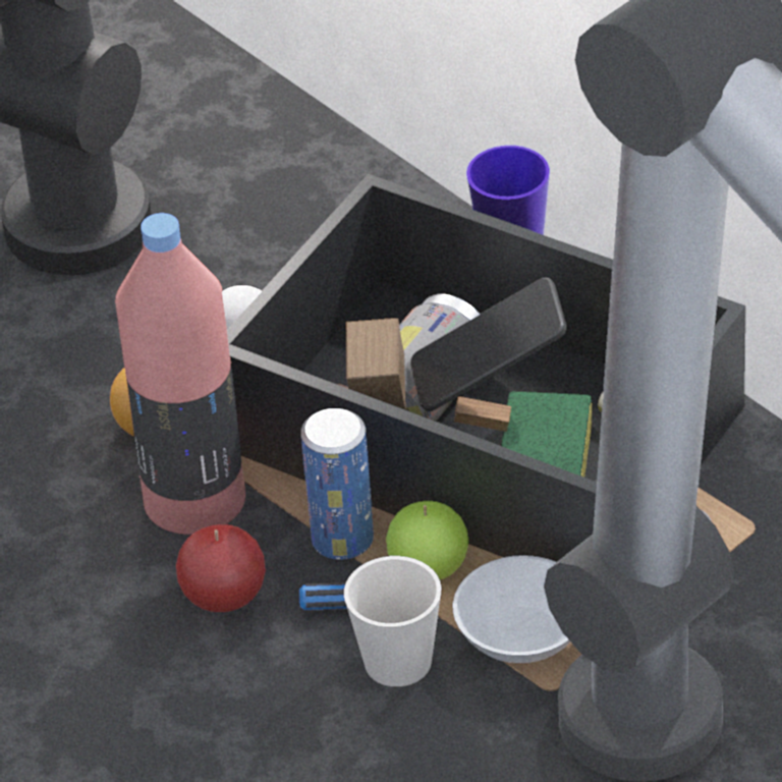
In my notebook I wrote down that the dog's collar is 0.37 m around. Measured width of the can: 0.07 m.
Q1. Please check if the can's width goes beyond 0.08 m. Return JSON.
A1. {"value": false}

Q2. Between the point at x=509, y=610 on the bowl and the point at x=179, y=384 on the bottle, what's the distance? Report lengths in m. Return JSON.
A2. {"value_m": 0.45}

